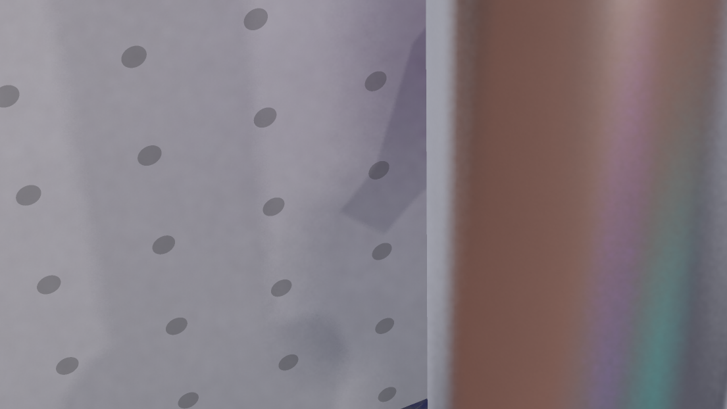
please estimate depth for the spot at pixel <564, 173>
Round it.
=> 30 centimeters
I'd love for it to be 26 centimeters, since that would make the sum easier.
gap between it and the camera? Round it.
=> 30 centimeters
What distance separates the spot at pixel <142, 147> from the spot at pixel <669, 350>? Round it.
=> 40 centimeters
